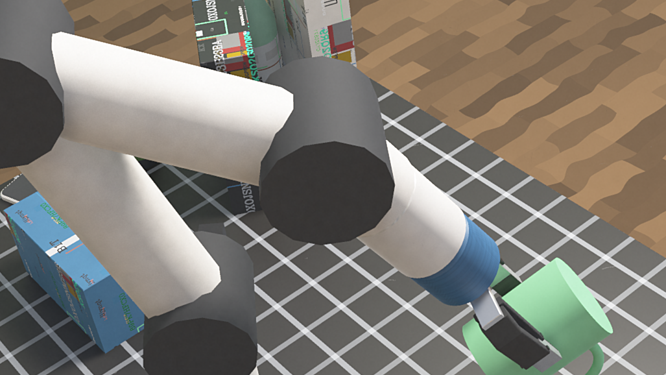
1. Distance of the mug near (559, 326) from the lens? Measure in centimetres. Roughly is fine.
105 centimetres
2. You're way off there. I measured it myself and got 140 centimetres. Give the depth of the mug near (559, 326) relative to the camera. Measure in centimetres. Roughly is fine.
140 centimetres
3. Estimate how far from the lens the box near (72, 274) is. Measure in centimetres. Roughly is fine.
165 centimetres
